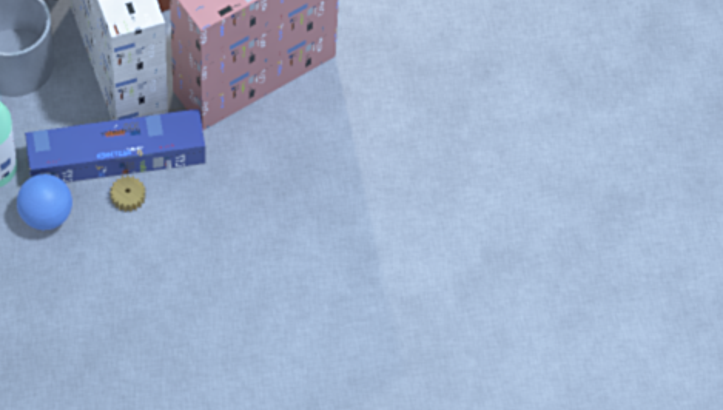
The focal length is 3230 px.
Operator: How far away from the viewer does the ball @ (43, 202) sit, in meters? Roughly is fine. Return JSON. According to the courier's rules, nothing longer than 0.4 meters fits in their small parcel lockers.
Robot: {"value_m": 3.3}
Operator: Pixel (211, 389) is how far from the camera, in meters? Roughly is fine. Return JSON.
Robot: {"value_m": 3.2}
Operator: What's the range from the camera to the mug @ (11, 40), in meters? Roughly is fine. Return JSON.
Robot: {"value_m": 3.4}
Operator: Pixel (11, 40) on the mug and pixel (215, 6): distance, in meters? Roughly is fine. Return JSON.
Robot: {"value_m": 0.3}
